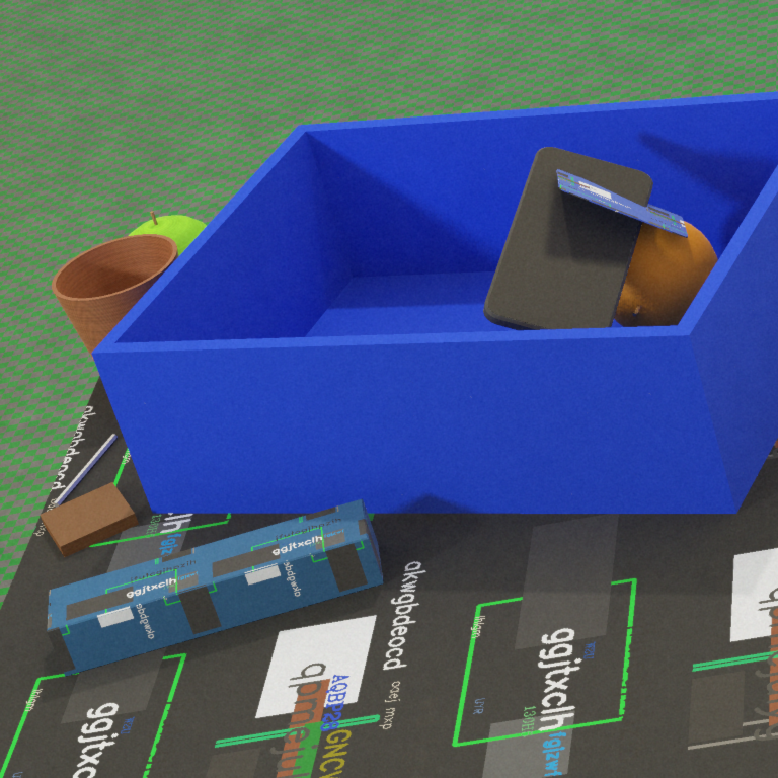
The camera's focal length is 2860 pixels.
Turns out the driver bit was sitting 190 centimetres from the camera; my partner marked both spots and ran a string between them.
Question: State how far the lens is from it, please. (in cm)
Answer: 190 centimetres

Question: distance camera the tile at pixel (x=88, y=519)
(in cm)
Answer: 183 centimetres

